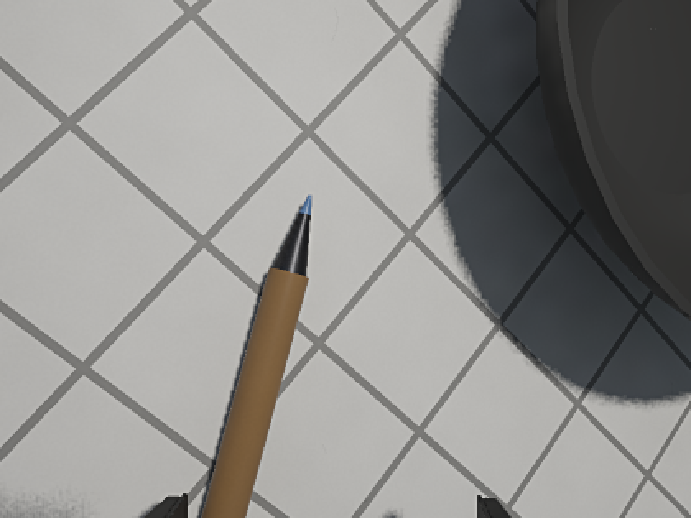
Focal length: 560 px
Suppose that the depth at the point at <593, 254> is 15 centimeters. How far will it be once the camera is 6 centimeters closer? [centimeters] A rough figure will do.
Going by the figure you gave, it's 9 centimeters.
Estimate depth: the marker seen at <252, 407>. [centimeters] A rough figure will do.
11 centimeters.
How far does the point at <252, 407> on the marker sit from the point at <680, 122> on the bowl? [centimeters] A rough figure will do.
14 centimeters
